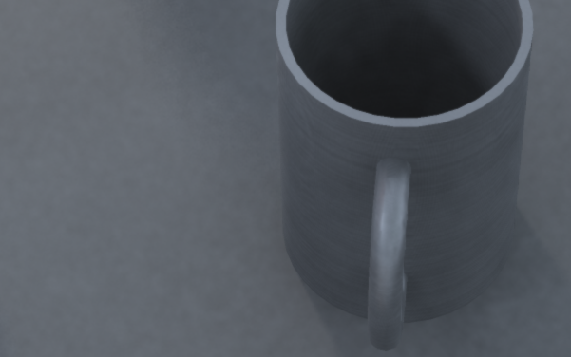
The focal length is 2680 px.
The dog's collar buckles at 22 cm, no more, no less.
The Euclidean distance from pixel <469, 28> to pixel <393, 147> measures 7.4 cm.
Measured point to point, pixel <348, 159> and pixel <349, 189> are 1.5 cm apart.
